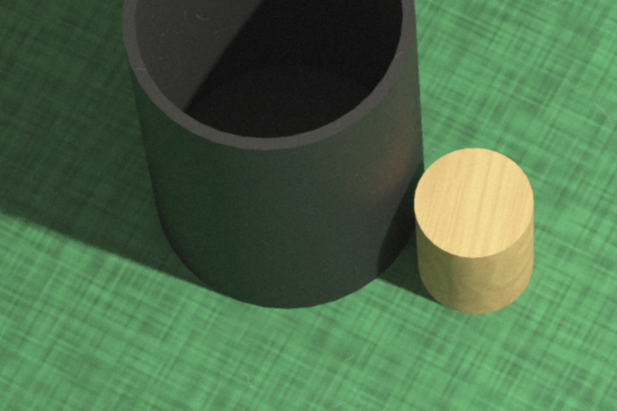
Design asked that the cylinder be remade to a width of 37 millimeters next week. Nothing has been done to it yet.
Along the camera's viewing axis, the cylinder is 1109 millimeters out.
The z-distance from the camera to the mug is 1163 millimeters.
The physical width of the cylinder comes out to 29 millimeters.
